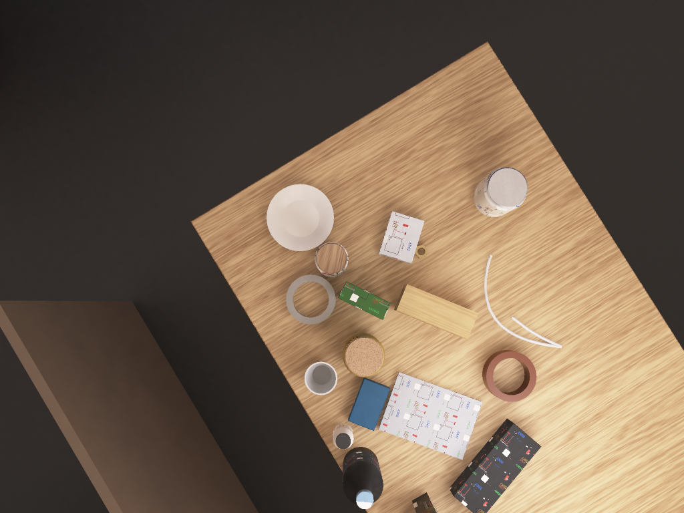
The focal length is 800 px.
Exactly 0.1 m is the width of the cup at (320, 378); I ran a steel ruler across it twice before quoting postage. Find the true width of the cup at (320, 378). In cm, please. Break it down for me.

Real size = 10.0 cm (given)
There's nothing to calculate: the width is 10.0 cm.
